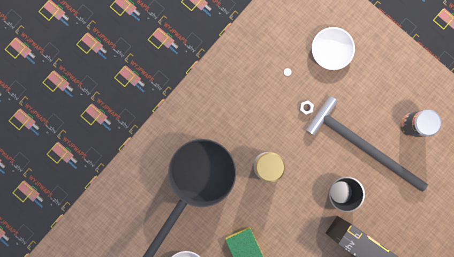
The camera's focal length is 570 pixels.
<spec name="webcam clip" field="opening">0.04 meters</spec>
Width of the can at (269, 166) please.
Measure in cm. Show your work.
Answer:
Distance ≈ 139.5 cm
Opposite edges: (258, 155), (280, 177)
Span in the image = √((280 − 258)² + (177 − 155)²) = 31 px
Actual span = distance × span in the image ÷ focal length = 139.5 × 31 ÷ 570 = 7.6 cm
